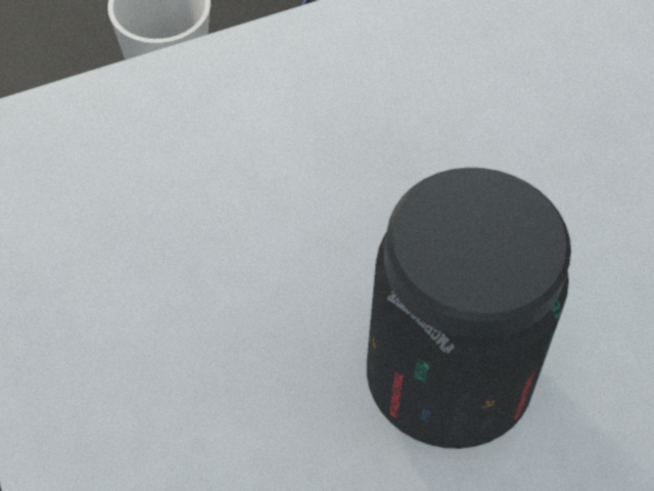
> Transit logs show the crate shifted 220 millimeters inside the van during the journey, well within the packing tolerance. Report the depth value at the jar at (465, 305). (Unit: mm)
Estimated at 372 mm.
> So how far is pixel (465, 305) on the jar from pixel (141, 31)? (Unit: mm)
About 551 mm, straight-line.
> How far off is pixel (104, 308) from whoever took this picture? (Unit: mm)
I'd say 481 mm.
